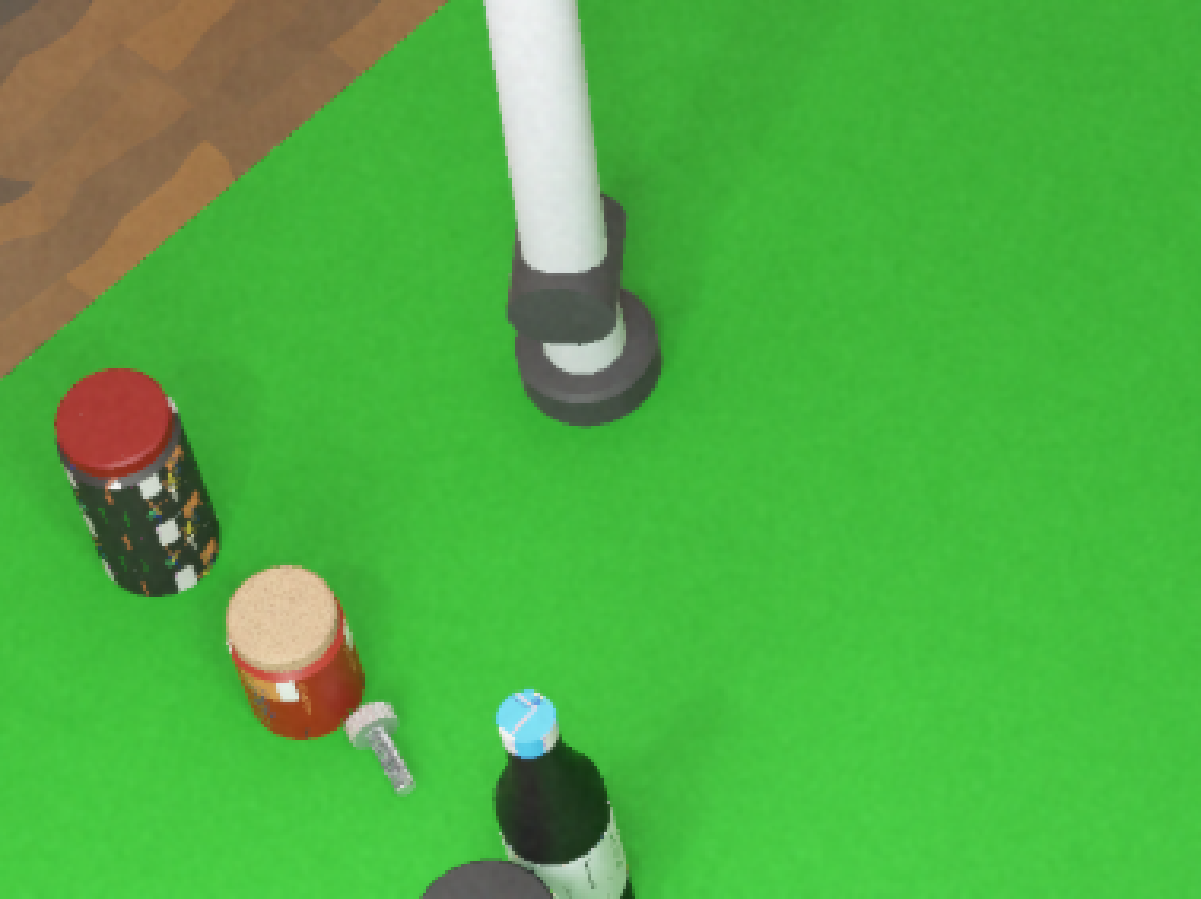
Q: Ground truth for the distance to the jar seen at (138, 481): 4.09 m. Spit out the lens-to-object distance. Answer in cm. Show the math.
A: Distance from the camera = 409.0 cm, as given
No estimate is needed, so the answer is 409.0 cm.
